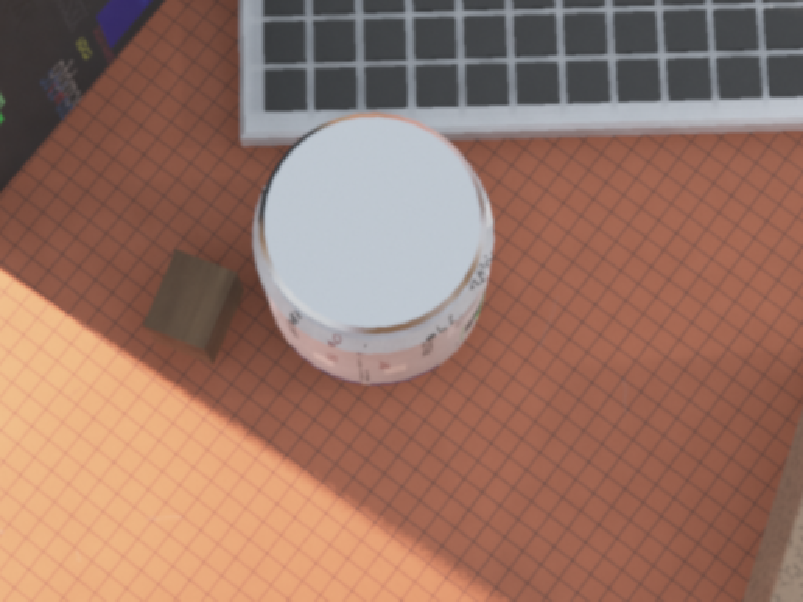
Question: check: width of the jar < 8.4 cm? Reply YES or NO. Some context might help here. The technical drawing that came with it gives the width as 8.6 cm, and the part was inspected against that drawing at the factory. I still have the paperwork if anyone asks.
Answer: NO.

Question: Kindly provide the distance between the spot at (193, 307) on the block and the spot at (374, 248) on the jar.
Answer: 9.7 cm

